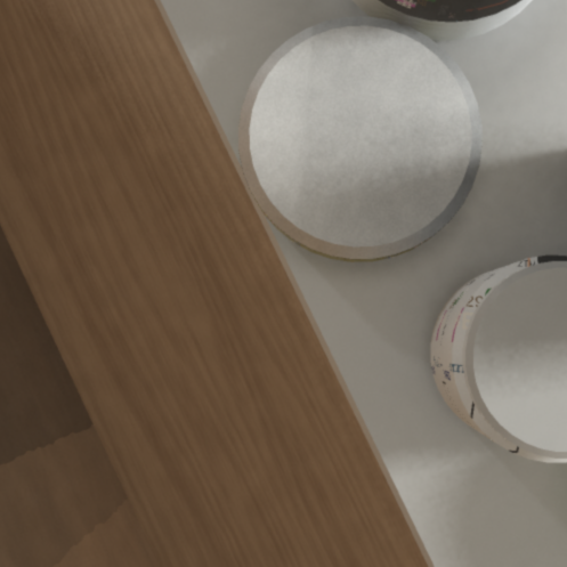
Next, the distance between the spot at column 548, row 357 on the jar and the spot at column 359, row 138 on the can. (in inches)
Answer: 5.2 in
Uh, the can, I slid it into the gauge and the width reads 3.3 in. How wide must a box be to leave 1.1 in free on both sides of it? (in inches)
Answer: 5.5 in
